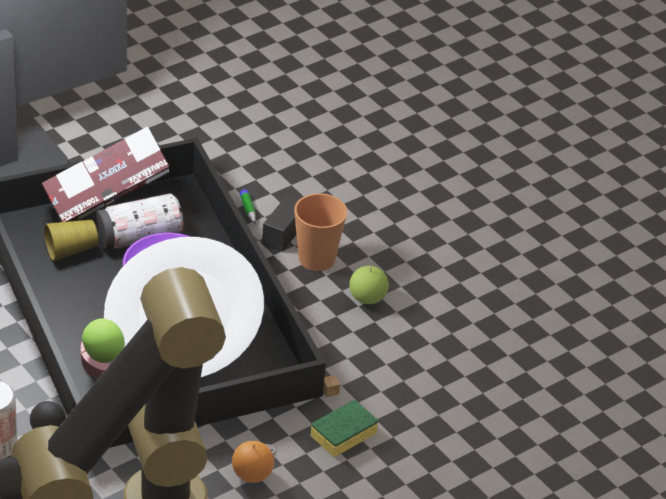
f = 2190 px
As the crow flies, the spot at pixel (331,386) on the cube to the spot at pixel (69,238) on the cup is 0.5 m.
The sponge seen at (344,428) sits 3.4 m from the camera.
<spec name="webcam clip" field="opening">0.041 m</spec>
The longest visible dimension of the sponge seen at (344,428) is 0.1 m.
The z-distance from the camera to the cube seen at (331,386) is 3.5 m.
